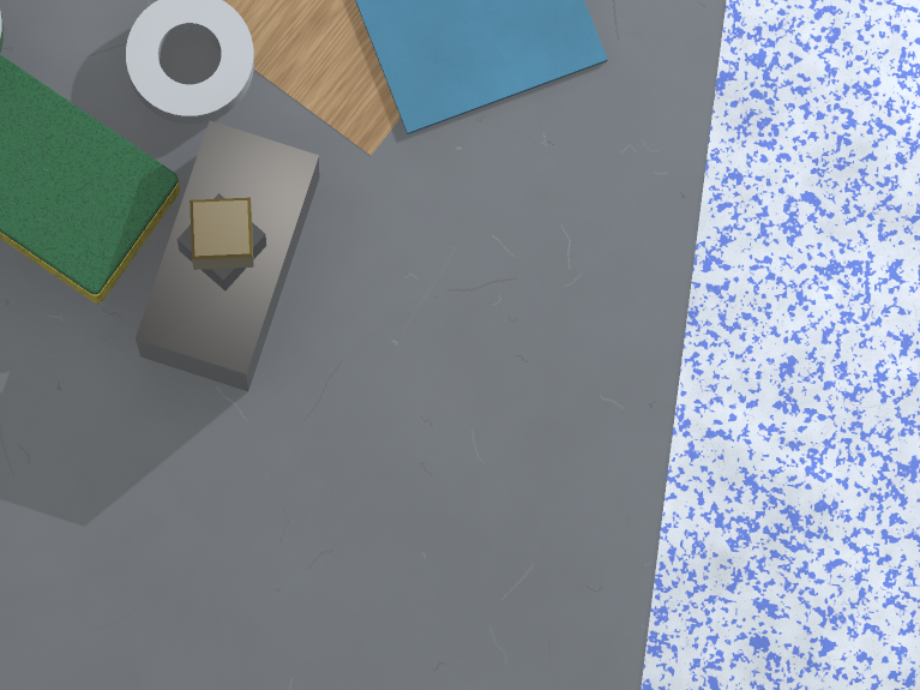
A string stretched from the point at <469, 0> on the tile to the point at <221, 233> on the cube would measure 22 cm.
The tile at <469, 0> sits 199 cm from the camera.
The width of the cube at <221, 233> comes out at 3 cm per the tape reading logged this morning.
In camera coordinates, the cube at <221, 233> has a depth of 196 cm.
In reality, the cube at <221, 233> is 3 cm wide.
